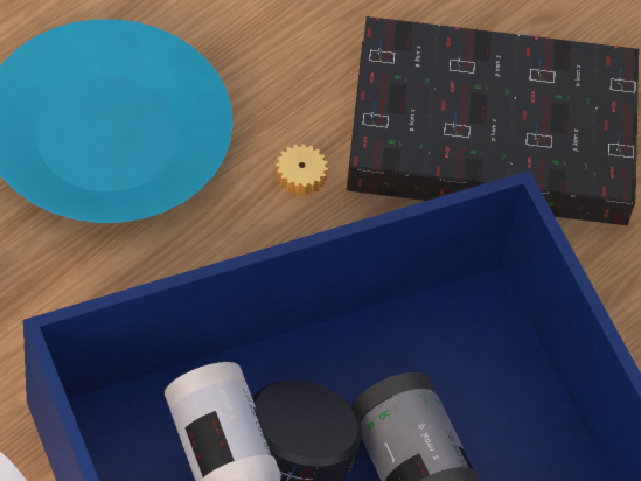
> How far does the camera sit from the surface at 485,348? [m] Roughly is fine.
1.8
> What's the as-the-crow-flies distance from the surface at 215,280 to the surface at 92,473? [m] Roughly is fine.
0.2
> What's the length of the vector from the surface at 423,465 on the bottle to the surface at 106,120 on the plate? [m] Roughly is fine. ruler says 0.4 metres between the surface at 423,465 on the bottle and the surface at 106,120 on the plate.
0.4
